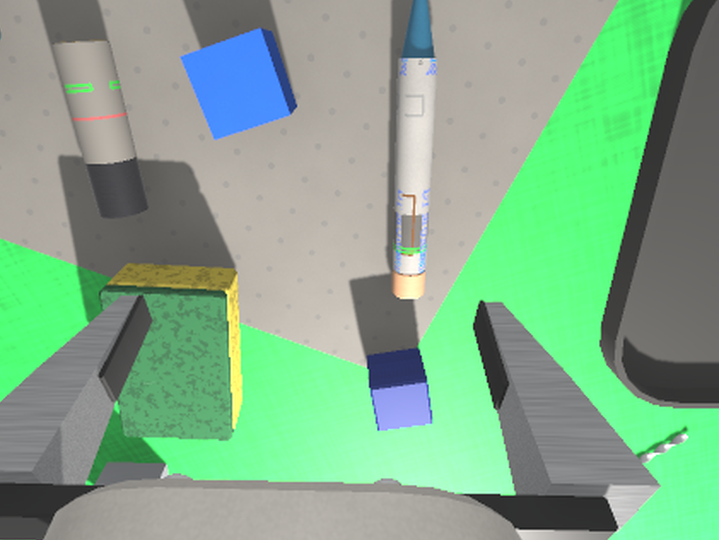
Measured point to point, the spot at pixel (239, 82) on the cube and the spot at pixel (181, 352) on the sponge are 0.12 metres apart.
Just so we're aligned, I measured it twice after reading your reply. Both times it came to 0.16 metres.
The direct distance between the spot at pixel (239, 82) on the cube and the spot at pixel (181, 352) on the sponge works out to 0.16 metres.
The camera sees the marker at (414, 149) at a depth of 0.25 metres.
